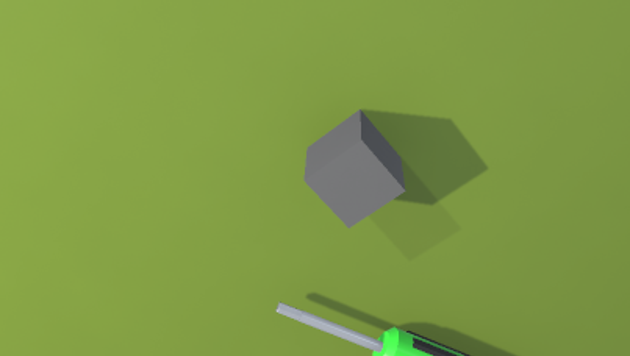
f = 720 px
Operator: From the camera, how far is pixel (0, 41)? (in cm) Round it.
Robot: 26 cm.
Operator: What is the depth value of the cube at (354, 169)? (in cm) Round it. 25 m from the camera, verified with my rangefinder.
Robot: 25 m can't be right. It looks like about 25 cm.
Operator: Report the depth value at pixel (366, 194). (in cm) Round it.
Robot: 25 cm.
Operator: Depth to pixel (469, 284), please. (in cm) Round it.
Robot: 30 cm.
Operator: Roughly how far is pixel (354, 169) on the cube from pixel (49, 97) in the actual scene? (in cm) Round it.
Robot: 11 cm.
